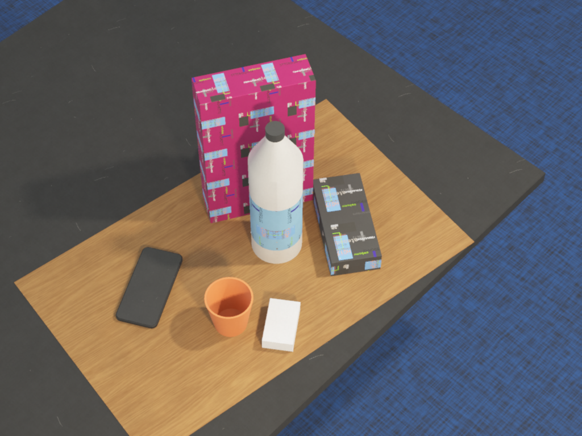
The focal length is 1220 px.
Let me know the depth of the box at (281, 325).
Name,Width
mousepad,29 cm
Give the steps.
True size ≈ 5.1 cm
Edge pixels: (265, 322), (296, 327)
Apparent size = √((296 - 265)² + (327 - 322)²) = 31 px
Depth = focal length · true size / apparent size = 1220 · 5.1 / 31 = 200.7 cm
